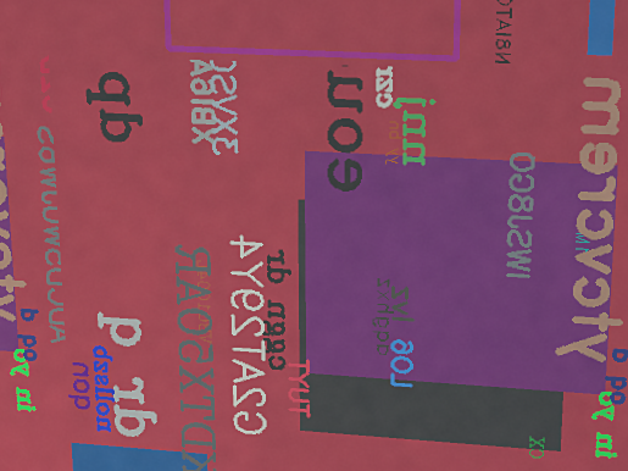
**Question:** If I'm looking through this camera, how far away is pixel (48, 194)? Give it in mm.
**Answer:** Somewhere near 394 millimeters.

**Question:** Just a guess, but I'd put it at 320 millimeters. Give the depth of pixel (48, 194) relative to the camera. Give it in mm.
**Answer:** Close to 394 millimeters.

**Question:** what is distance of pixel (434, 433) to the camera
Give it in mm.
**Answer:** Its depth is about 396 millimeters.

